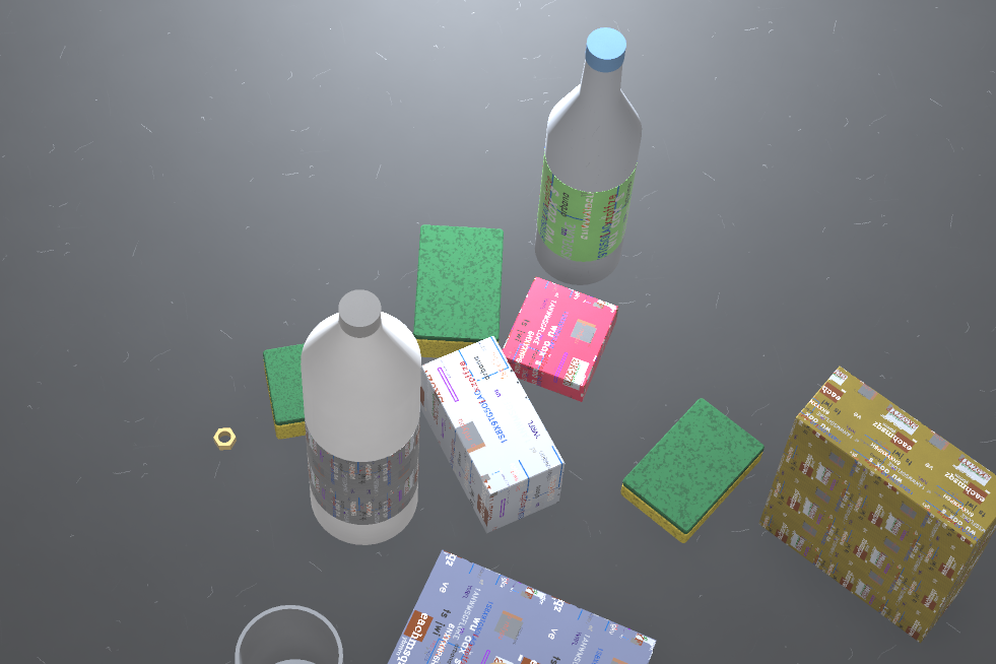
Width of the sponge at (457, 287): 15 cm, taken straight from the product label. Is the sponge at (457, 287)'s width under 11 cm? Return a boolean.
False
